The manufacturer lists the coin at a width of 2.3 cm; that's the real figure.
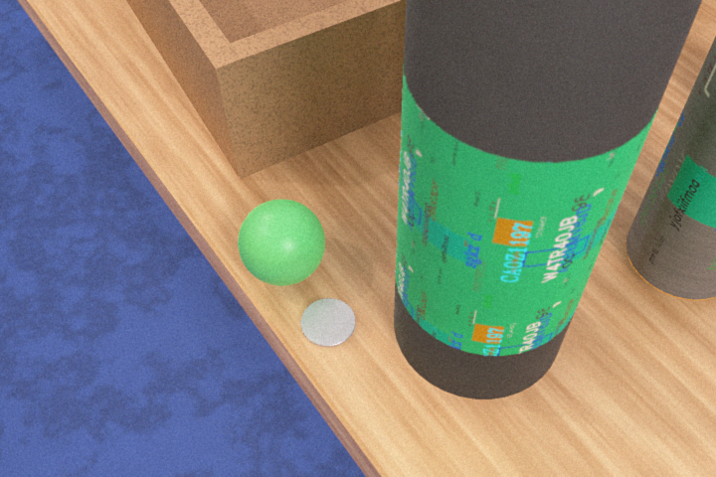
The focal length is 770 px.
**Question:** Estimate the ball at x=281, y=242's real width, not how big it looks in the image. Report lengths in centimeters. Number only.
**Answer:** 3.6

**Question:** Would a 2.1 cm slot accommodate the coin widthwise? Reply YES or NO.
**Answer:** NO

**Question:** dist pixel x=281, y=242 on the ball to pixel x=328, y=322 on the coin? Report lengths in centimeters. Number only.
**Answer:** 4.1

